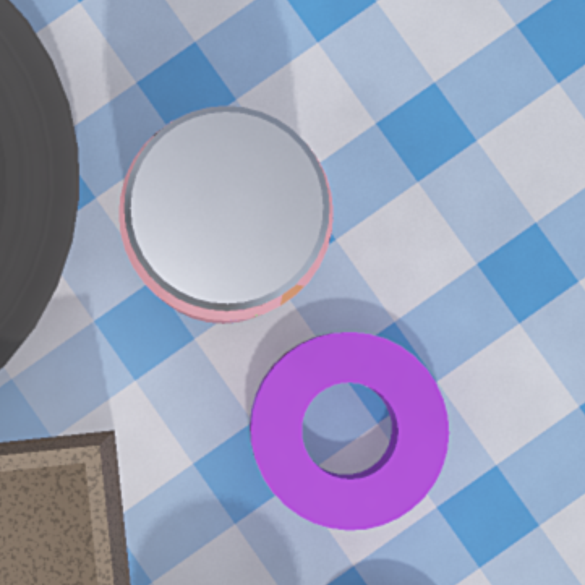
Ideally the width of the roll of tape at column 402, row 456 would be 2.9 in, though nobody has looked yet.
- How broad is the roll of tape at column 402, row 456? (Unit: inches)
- I'd estimate 2.6 in.
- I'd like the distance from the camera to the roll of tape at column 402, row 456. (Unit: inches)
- Depth: 19.7 in.
